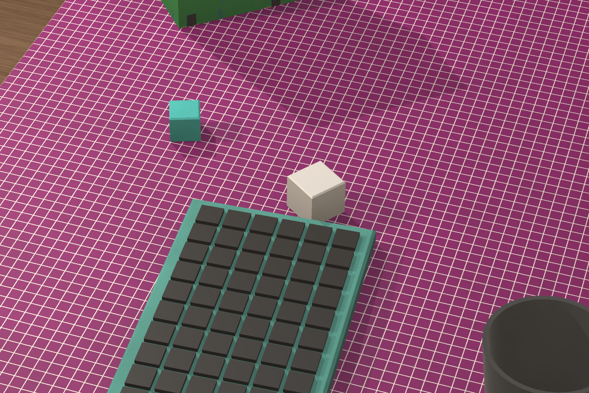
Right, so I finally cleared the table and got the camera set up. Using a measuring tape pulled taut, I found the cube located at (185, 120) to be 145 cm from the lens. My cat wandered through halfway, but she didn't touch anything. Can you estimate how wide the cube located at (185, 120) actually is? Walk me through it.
Depth = 145.0 cm, as given
Edge pixels: (169, 121), (200, 120)
Size in pixels = √((200 - 169)² + (121 - 120)²) = 31 px
Focal length ≈ 1600 px
True size = depth × size in pixels / focal length = 145.0 × 31 / 1600 = 2.8 cm
